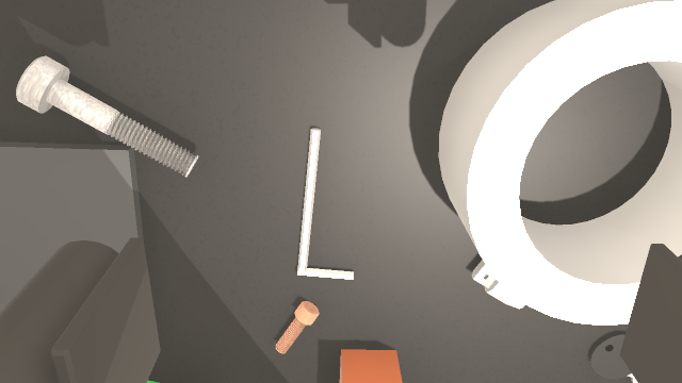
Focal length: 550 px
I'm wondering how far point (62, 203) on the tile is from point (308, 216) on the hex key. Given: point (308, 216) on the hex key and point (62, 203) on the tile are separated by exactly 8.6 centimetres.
8.6 centimetres

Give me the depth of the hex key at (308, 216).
20 centimetres

